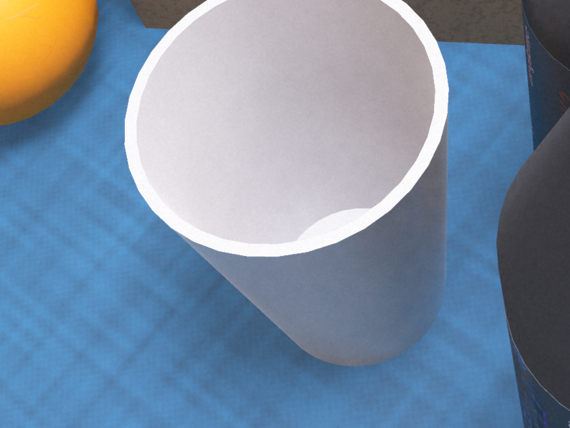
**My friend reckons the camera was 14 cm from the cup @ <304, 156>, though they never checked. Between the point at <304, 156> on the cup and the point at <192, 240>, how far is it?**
9.3 cm.

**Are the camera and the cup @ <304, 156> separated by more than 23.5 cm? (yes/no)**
Yes.

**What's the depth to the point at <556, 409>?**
22.9 cm.

